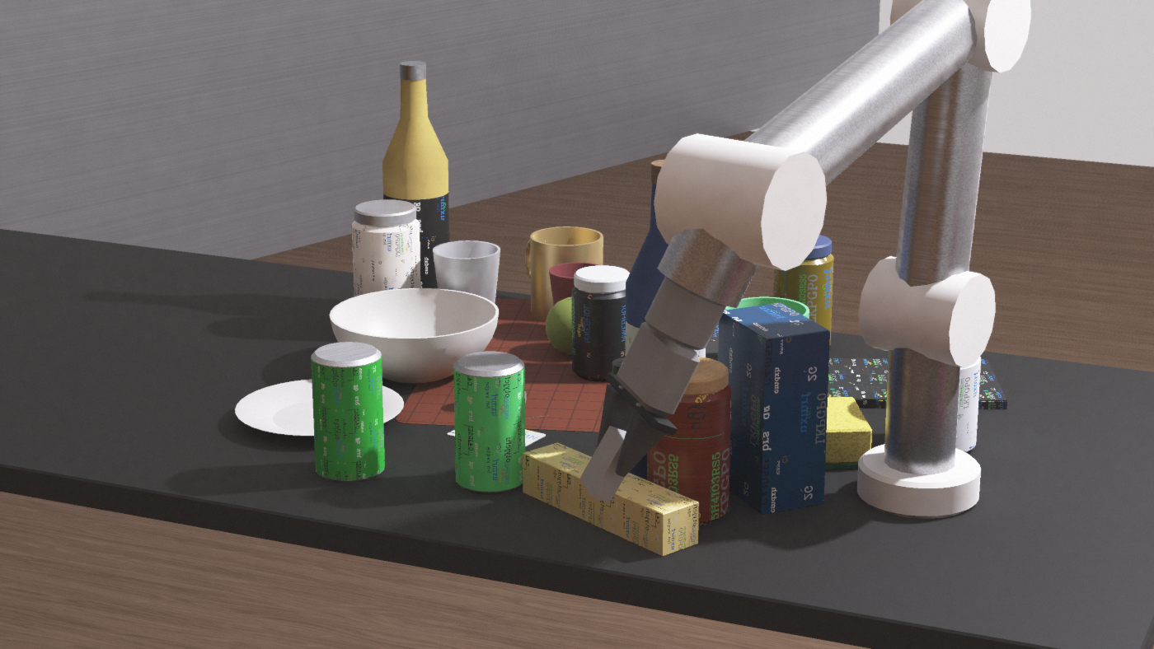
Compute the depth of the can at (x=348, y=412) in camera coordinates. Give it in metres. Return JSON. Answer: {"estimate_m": 2}
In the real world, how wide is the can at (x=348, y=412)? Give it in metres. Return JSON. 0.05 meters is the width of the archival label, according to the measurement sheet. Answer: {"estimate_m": 0.07}
